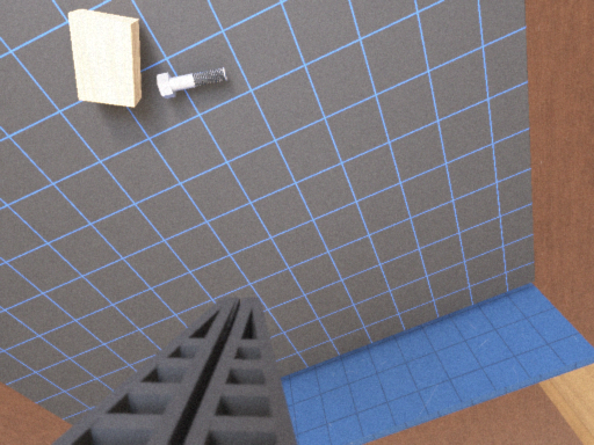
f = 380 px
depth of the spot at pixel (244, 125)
38.5 centimetres
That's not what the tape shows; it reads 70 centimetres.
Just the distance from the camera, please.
70 centimetres
